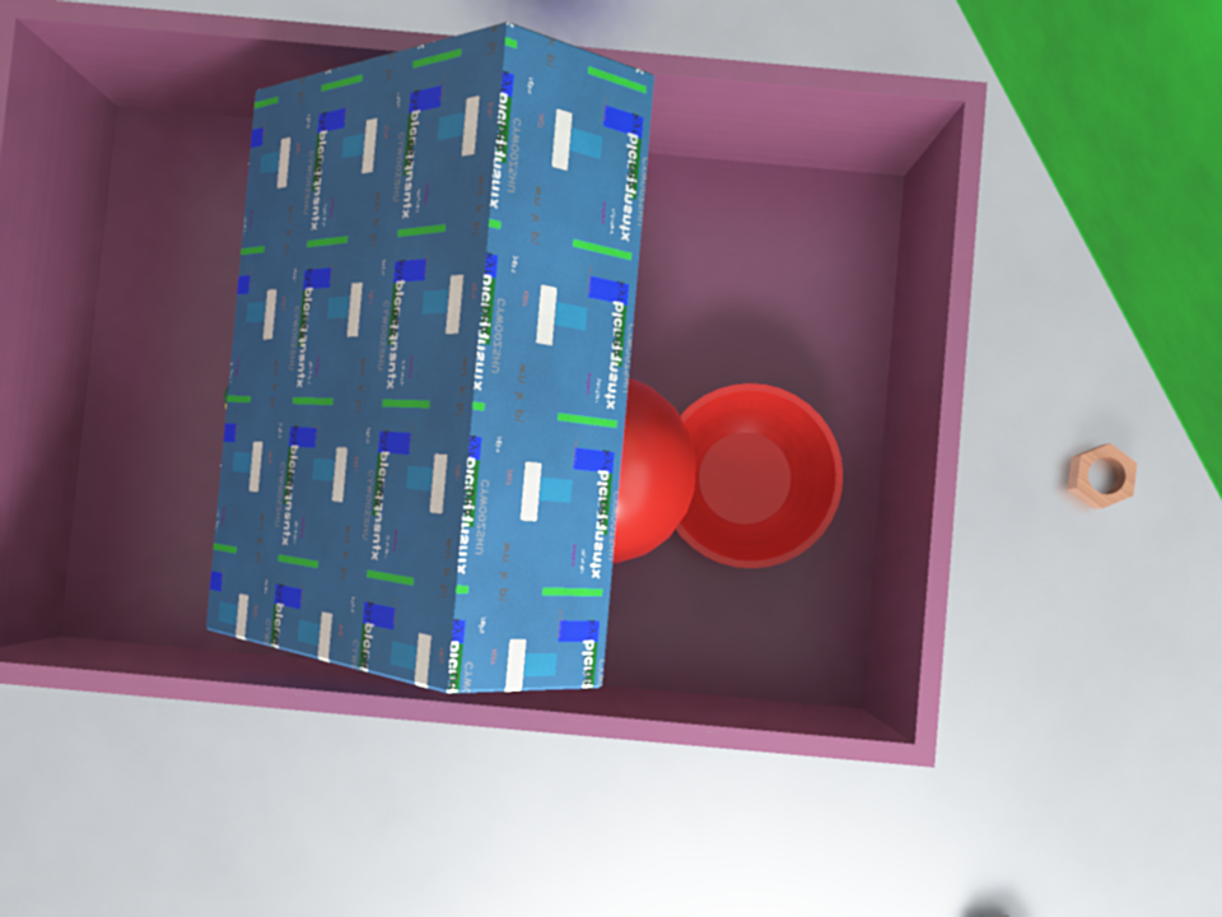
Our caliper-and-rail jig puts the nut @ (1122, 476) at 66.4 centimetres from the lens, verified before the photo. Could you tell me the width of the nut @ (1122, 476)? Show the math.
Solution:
Distance = 66.4 cm, as given
Edge pixels: (1070, 489), (1136, 462)
Apparent size = √((1136 − 1070)² + (489 − 462)²) = 71 px
Focal length ≈ 1480 px
Real size = distance × apparent size ÷ focal length = 66.4 × 71 ÷ 1480 = 3.2 cm
